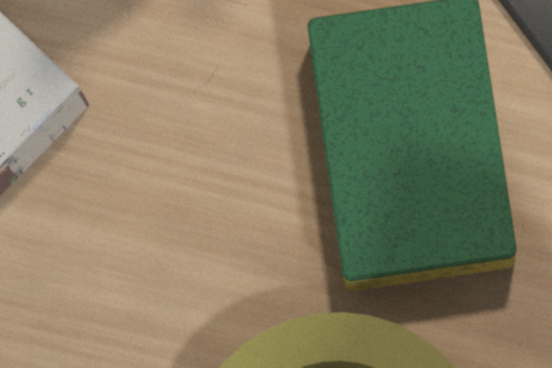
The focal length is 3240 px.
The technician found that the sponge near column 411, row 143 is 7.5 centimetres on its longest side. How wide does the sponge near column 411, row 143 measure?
4.7 centimetres
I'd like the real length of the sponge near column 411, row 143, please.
7.5 centimetres, going by the figure you gave.
